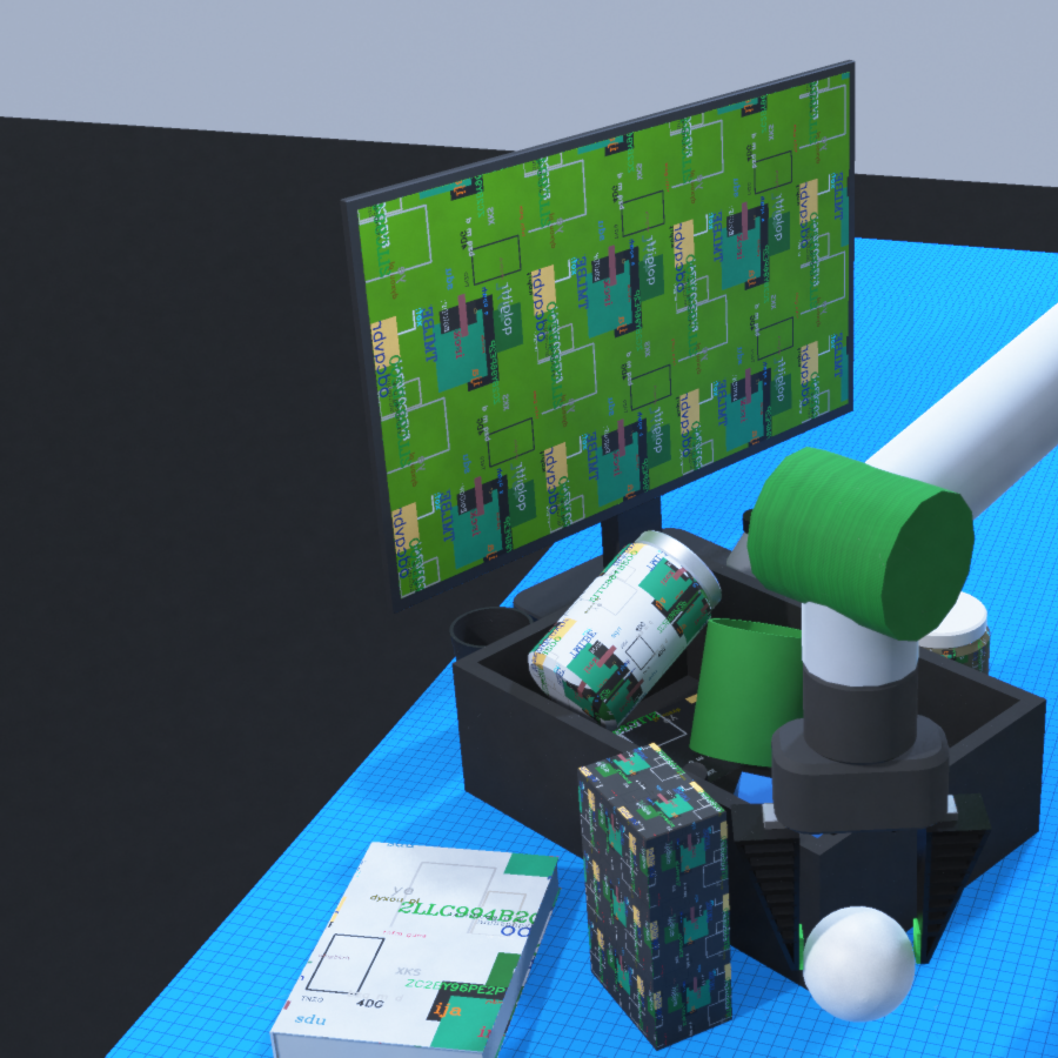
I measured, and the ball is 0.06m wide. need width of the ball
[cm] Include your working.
Actual size = 6.0 cm, as given
No estimate is needed, so the answer is 6.0 cm.
